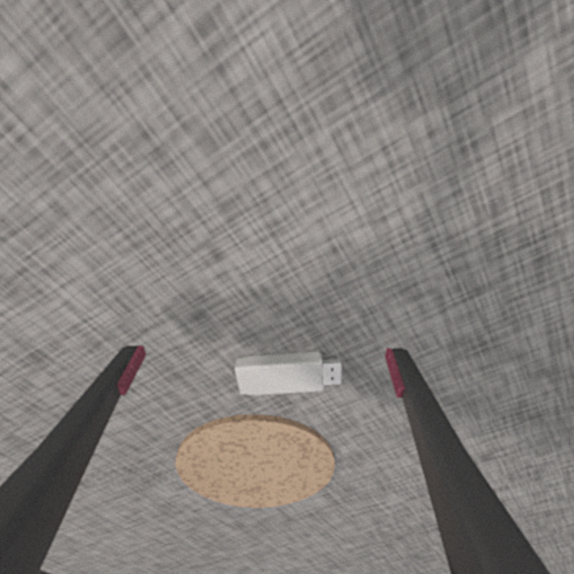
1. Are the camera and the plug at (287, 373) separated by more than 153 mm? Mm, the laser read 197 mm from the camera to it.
Yes.
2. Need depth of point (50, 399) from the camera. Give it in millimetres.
223 mm.
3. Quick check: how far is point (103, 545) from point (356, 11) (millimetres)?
444 mm.
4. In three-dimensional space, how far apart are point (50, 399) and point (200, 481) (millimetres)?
119 mm.
